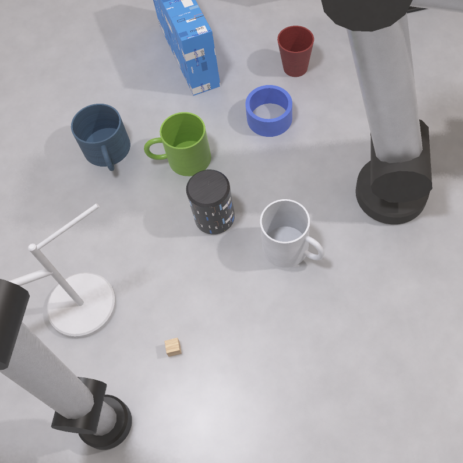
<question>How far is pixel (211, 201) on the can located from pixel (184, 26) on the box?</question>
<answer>35.8 centimetres</answer>
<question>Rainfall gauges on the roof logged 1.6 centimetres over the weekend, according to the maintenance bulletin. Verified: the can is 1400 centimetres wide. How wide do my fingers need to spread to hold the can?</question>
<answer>About 6.9 centimetres, going by the photo. Is 1400 centimetres a typo?</answer>
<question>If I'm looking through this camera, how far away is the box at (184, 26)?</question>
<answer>114.3 centimetres</answer>
